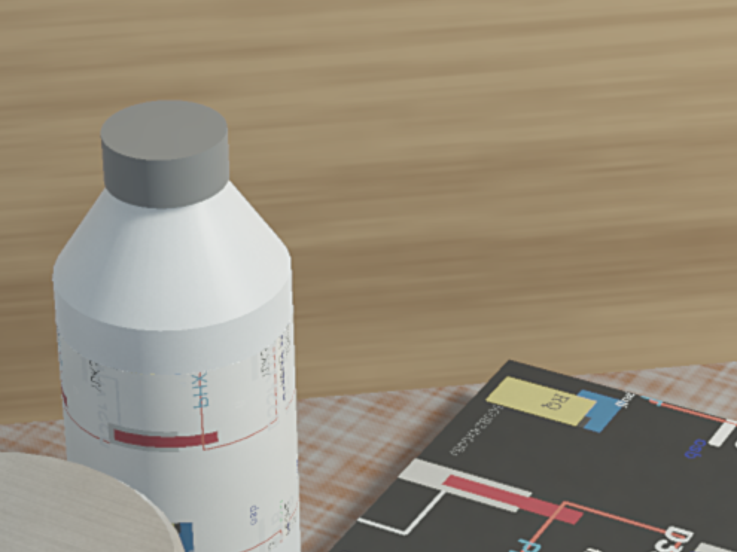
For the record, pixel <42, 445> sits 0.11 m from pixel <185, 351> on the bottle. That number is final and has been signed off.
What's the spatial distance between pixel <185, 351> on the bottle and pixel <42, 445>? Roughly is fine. 0.11 m
